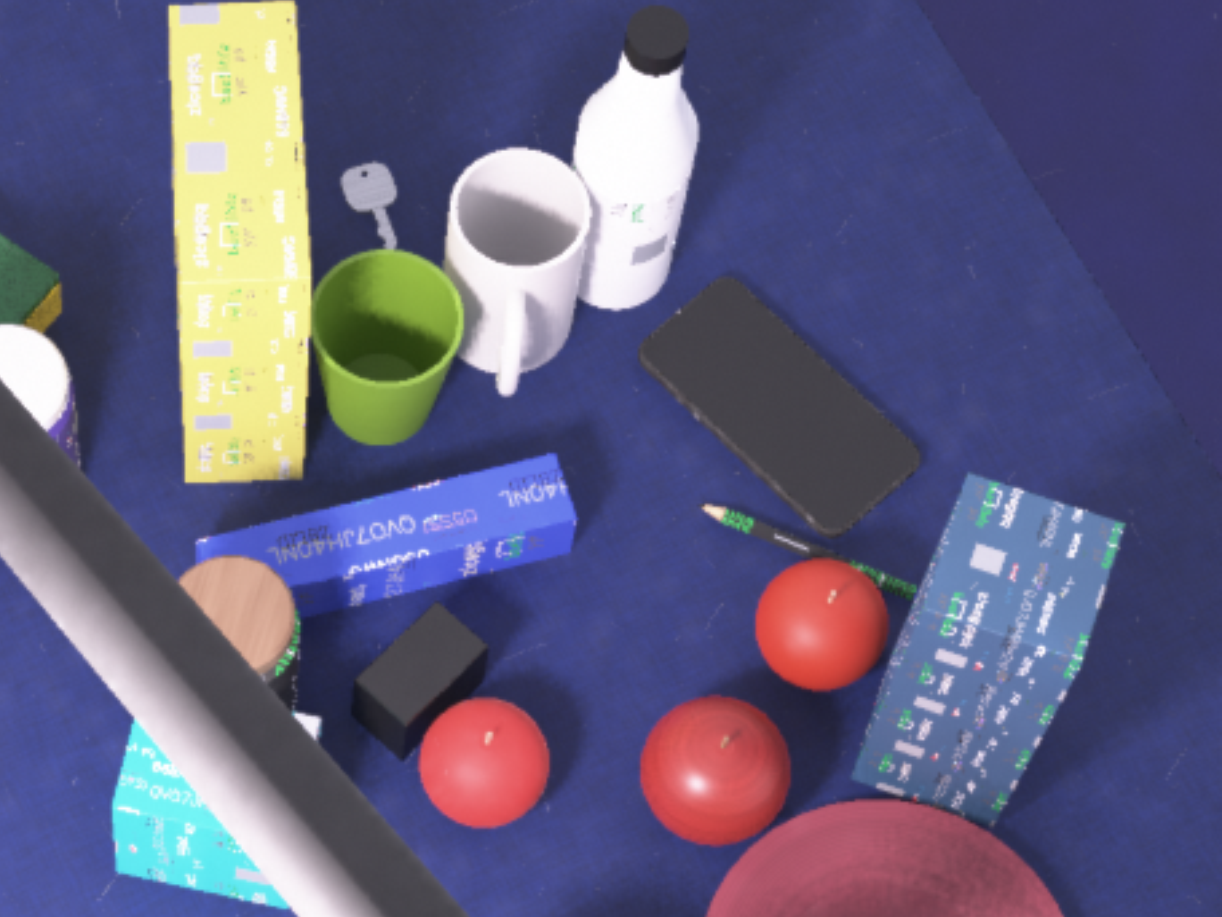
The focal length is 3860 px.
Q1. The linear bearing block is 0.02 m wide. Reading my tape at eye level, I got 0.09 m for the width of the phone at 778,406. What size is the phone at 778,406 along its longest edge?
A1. About 0.19 m.

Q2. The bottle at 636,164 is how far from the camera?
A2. About 2.47 m.

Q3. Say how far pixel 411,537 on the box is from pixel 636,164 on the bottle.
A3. About 0.28 m.

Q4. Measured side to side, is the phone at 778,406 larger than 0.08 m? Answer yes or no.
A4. Yes.

